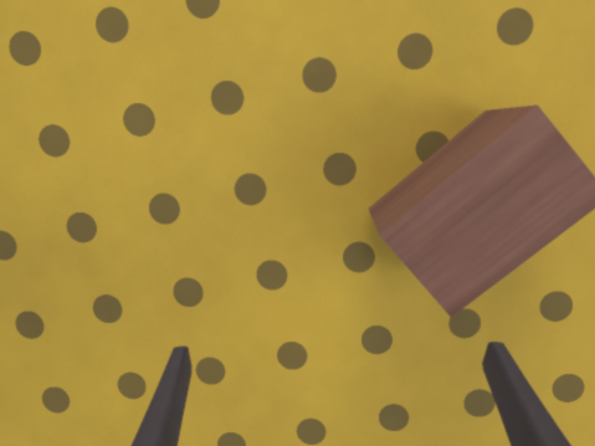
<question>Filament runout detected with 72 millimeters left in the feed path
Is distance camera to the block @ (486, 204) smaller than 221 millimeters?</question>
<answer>Yep</answer>
